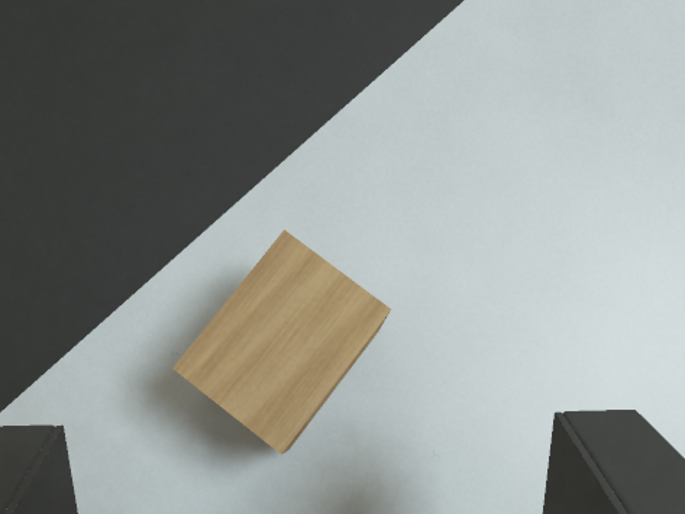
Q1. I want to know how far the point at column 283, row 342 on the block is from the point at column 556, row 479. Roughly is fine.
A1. Just about 5 centimetres.

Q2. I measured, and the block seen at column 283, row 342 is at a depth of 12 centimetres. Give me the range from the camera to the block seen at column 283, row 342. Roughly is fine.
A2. Based on your figure, 12 centimetres.

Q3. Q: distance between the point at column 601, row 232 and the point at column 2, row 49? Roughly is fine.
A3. I get 14 centimetres.

